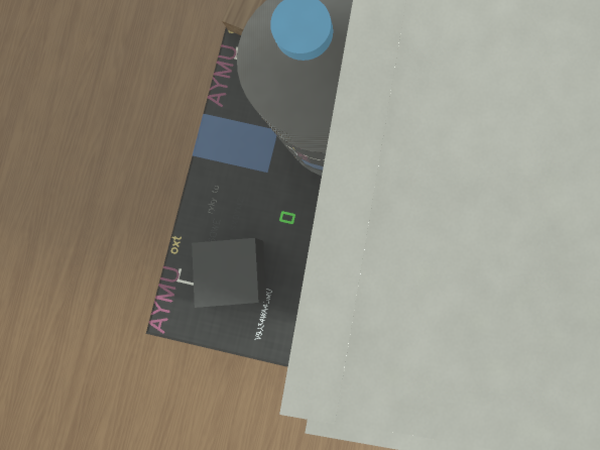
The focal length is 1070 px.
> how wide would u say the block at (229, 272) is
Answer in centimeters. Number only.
5
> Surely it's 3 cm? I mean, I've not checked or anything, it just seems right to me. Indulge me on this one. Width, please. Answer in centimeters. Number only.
5
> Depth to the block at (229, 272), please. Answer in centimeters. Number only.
77
